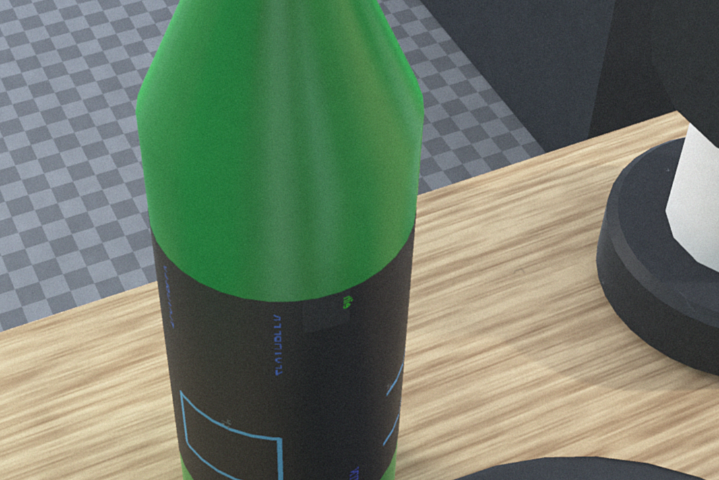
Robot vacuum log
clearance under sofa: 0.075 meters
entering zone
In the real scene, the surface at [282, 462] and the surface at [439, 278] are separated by 0.171 meters, point to point.
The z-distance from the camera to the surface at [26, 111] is 1.576 meters.
